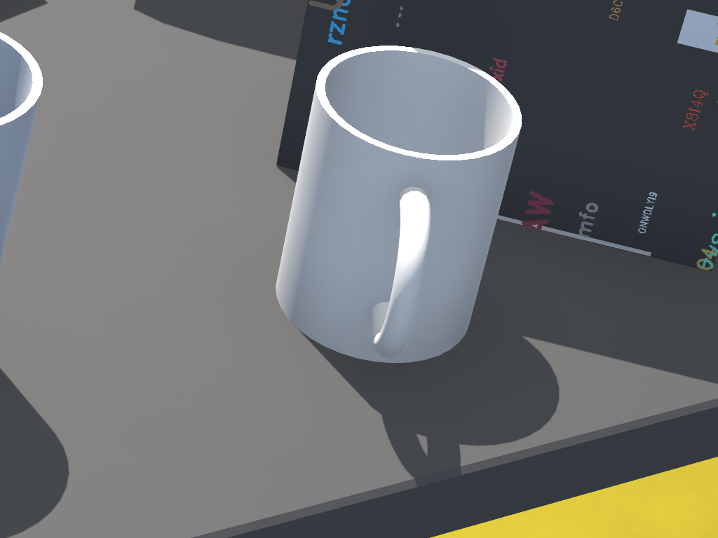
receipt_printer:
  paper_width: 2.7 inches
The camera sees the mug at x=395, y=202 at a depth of 29.5 inches.
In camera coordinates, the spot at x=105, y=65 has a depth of 35.8 inches.
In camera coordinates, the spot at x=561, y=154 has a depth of 33.5 inches.
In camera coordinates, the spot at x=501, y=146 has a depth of 29.6 inches.
